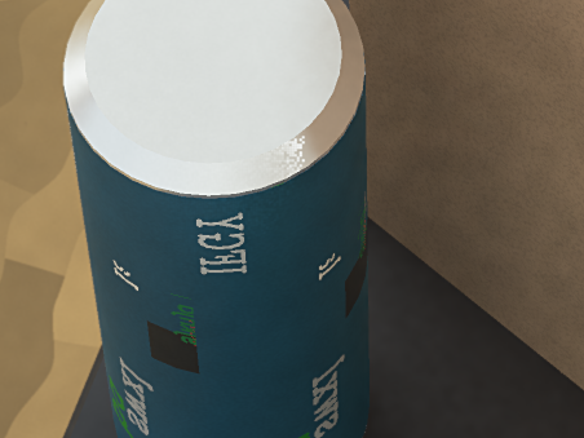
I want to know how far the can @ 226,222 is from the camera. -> approx. 59.8 cm
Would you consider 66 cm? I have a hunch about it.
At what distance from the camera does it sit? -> approx. 59.8 cm
